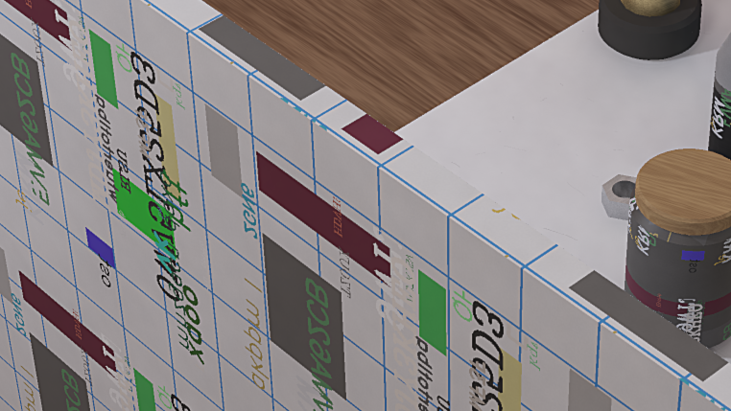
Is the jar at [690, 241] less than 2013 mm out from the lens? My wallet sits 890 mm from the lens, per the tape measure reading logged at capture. yes
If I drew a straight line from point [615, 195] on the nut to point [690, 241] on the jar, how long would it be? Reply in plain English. In the real scene, point [615, 195] on the nut and point [690, 241] on the jar are separated by 185 mm, point to point.
